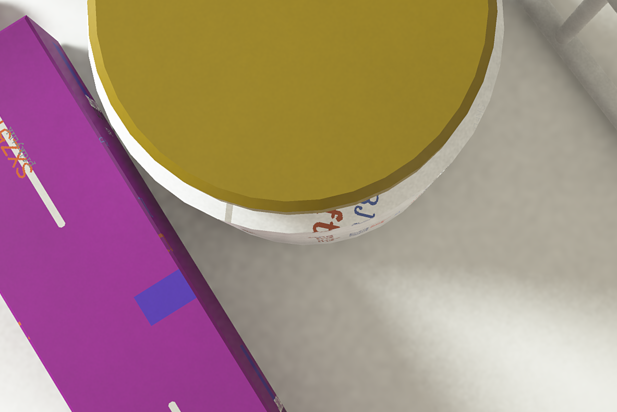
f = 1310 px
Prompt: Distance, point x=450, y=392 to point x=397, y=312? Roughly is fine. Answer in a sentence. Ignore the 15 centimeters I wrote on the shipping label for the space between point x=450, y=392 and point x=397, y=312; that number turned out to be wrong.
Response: A string stretched from point x=450, y=392 to point x=397, y=312 would measure 3 centimeters.

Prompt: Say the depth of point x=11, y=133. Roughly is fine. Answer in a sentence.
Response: Along the camera's viewing axis, point x=11, y=133 is 34 centimeters out.

